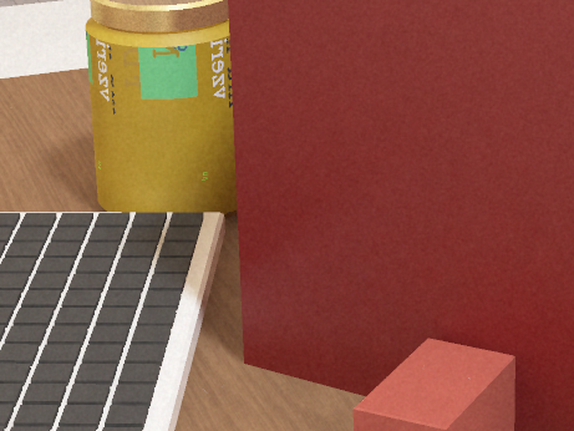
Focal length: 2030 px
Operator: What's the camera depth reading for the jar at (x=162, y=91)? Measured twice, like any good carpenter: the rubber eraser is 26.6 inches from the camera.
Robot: 40.5 inches
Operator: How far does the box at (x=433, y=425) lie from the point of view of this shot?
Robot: 30.7 inches
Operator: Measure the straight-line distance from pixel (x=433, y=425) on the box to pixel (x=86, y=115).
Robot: 19.9 inches
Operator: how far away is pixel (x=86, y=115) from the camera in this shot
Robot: 48.6 inches
